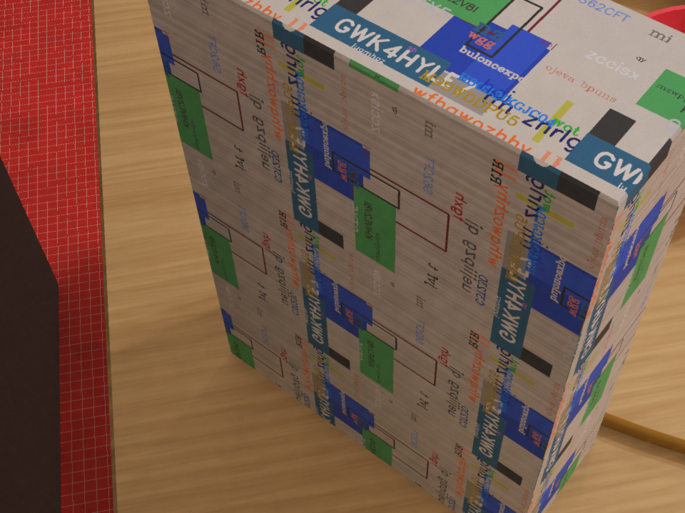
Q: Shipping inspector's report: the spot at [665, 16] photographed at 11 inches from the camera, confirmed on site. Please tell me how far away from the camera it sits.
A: 11 inches
